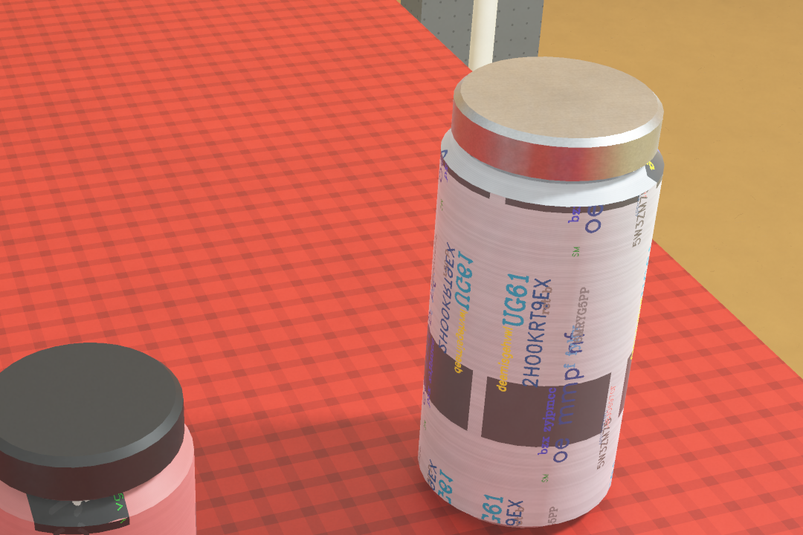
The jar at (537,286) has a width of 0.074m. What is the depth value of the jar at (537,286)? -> 0.47m
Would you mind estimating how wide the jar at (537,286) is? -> 0.074m
